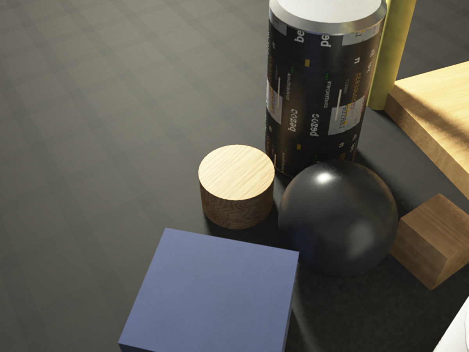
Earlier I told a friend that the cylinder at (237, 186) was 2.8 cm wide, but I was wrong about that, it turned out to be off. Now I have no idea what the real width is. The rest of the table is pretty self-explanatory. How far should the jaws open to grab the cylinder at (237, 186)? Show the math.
Distance from the camera ≈ 30.5 cm
Edges: (200, 186), (273, 186)
Span in the image = 273 - 200 = 73 px
Focal length ≈ 490 px
Actual span = distance from the camera × span in the image / focal length = 30.5 × 73 / 490 = 4.5 cm
